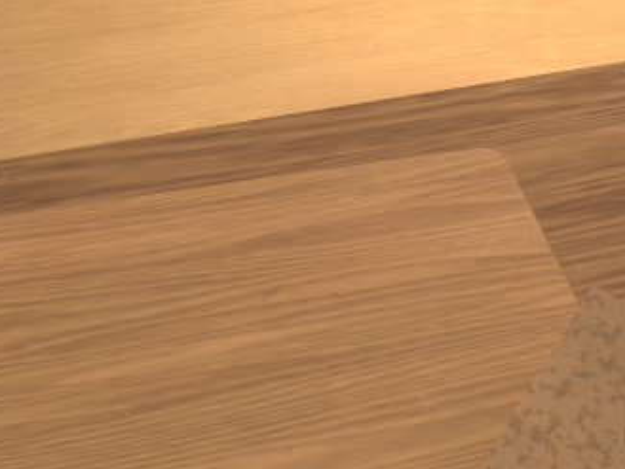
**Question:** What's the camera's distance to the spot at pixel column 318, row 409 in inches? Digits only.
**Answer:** 11

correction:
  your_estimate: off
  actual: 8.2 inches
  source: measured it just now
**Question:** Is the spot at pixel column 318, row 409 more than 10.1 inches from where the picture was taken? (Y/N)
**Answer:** N.

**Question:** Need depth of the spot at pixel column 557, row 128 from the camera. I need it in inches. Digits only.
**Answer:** 11

